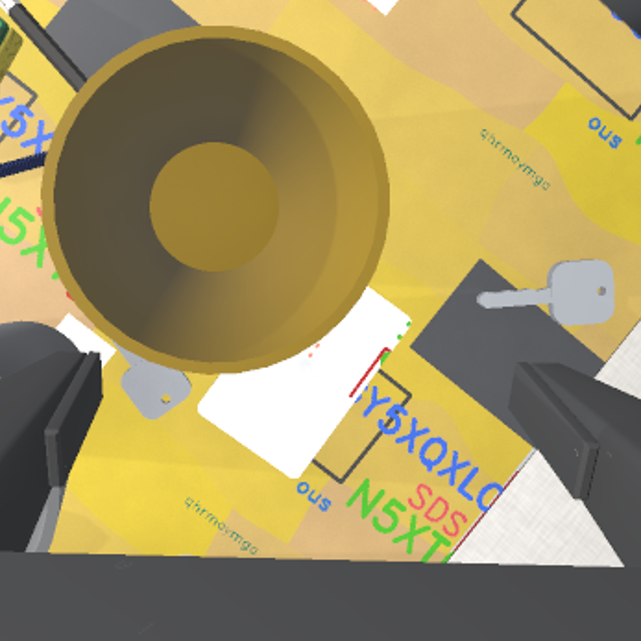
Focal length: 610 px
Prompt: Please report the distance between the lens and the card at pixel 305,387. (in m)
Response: 0.269 m.

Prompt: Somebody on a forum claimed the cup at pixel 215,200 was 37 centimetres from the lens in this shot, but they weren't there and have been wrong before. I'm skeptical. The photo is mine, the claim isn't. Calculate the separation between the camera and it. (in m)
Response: 0.245 m.

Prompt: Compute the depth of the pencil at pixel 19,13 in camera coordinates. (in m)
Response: 0.216 m.

